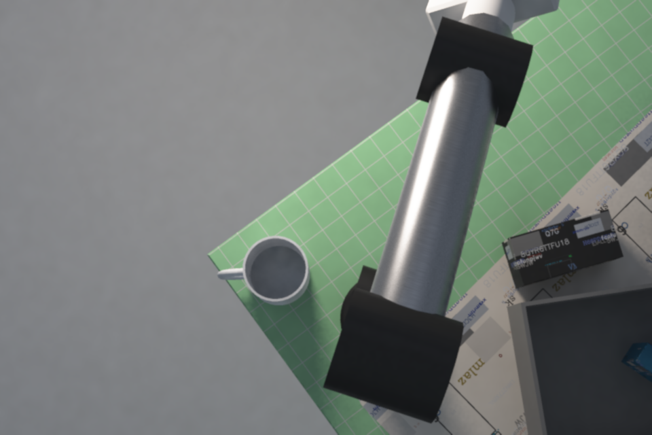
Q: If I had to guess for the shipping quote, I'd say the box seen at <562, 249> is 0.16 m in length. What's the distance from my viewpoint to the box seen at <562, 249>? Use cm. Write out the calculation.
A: Physical span ~ 14.5 cm
Opposite edges: (508, 264), (615, 233)
Span in pixels = sqrt((615 - 508)**2 + (264 - 233)**2) = 111 px
Focal length ~ 1200 px
Depth = focal length * physical span / span in pixels = 1200 * 14.5 / 111 = 156.8 cm
